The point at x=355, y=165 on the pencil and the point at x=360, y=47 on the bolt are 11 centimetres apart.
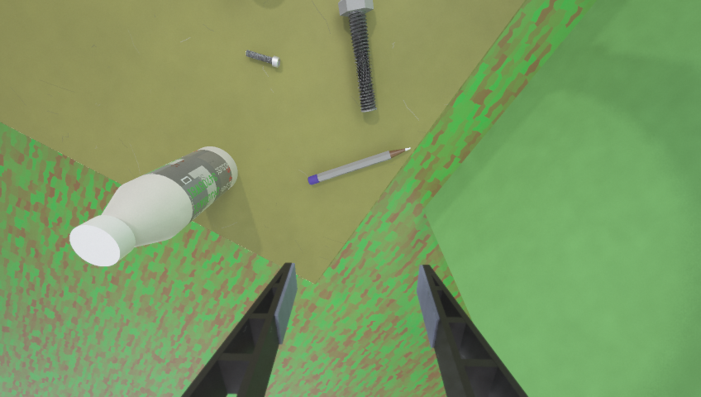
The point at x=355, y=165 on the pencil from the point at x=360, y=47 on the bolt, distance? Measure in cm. 11 cm
